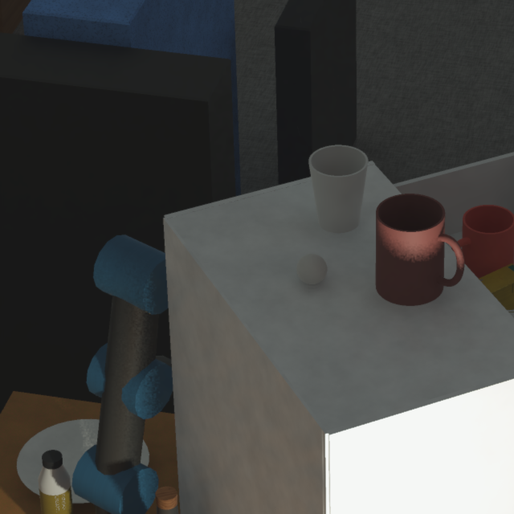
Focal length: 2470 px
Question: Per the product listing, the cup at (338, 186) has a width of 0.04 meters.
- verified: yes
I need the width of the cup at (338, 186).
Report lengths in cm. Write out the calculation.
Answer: Actual size = 4.0 cm (as stated)
There's nothing to calculate: the width is 4.0 cm.
